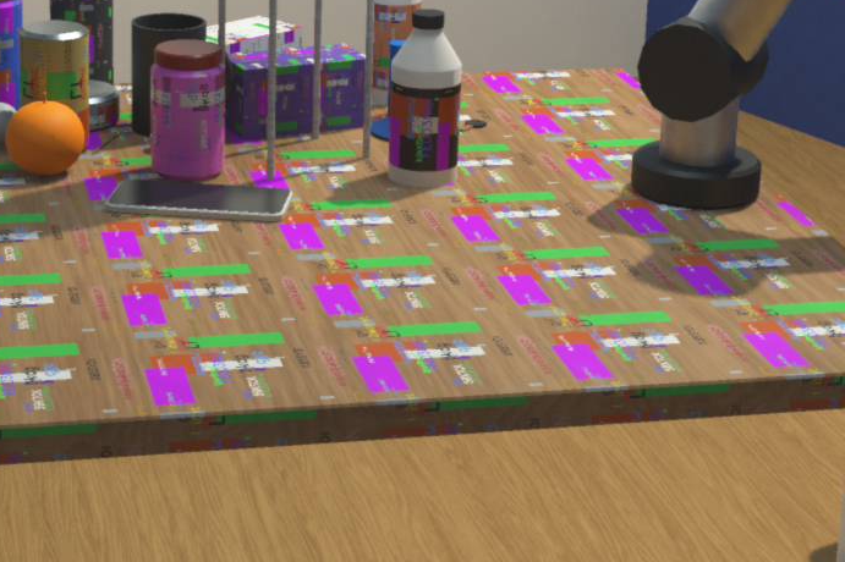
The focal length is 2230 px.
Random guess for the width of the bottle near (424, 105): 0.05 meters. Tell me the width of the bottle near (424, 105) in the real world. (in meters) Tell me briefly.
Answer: I'd say 0.06 meters.
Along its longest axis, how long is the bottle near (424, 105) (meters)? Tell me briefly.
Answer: Maybe 0.17 meters.
